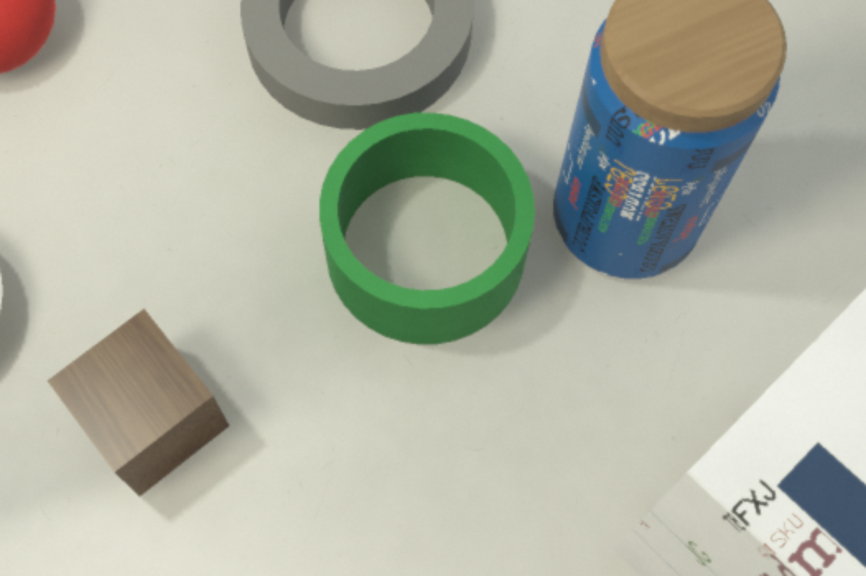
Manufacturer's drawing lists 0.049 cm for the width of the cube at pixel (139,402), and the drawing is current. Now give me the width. It looks closer to 0.049 m, so I'd double-check that 0.049 cm.
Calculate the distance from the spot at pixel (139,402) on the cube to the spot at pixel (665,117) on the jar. 0.233 m
